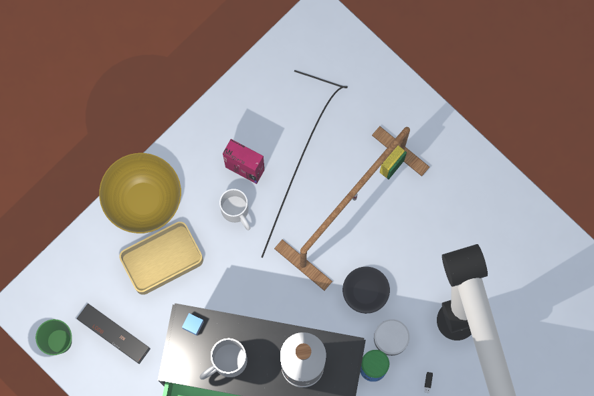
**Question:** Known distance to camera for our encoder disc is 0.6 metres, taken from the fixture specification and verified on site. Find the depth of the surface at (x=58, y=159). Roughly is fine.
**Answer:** 4.6 metres

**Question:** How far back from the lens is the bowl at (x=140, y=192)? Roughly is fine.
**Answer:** 4 metres

